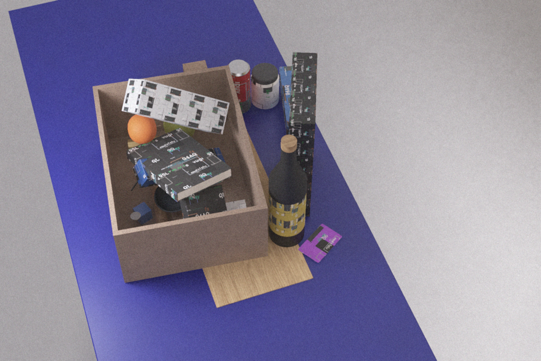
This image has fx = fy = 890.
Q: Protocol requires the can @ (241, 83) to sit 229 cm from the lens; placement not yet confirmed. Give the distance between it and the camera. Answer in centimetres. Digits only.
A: 203
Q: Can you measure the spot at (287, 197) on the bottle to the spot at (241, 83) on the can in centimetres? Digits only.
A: 39
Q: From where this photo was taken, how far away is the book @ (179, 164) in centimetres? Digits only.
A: 184
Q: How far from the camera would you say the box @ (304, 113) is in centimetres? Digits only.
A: 171
